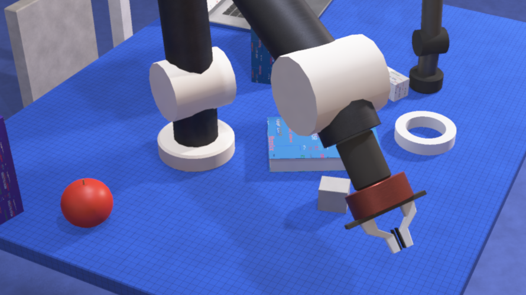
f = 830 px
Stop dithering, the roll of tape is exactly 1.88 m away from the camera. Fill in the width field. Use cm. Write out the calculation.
Distance ≈ 188.0 cm (as stated)
Endpoints: (394, 130), (455, 136)
Size in the image = sqrt((455 - 394)^2 + (136 - 130)^2) = 61 px
Actual size = distance * size in the image / focal length = 188.0 * 61 / 830 = 13.8 cm
